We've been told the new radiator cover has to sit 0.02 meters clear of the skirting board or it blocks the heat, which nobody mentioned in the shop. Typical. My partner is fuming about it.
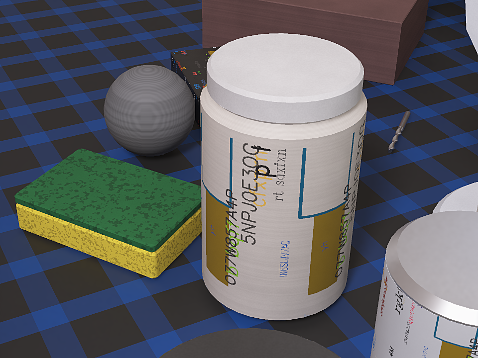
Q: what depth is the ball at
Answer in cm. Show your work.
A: True span ≈ 6.5 cm
Edges: (103, 110), (194, 110)
Span in the image = 194 − 103 = 91 px
Focal length ≈ 800 px
Depth = focal length × true span / span in the image = 800 × 6.5 / 91 = 57.1 cm
